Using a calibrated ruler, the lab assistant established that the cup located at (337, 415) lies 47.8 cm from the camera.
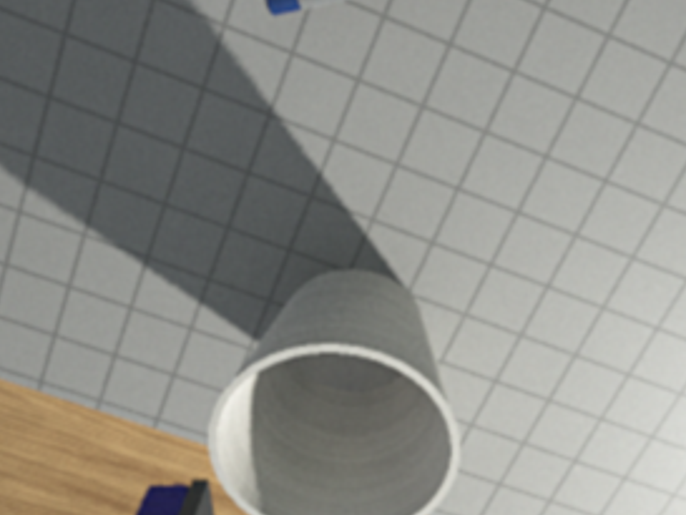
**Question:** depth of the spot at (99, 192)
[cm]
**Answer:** 45.4 cm

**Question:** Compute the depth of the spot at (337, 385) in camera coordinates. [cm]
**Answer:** 49 cm

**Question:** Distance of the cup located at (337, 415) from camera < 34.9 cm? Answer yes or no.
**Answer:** no

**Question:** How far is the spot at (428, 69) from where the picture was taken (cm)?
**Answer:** 40.7 cm

